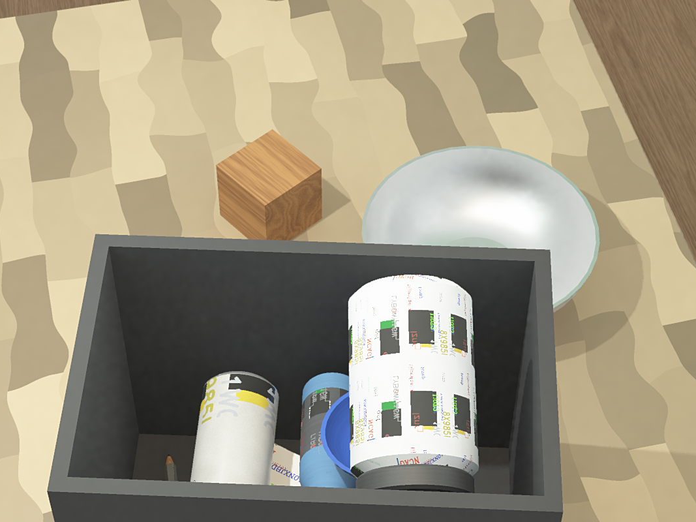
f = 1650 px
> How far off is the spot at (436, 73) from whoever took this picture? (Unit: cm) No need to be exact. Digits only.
151
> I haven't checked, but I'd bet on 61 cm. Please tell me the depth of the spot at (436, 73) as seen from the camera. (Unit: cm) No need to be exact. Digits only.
151
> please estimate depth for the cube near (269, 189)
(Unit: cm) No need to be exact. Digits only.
133
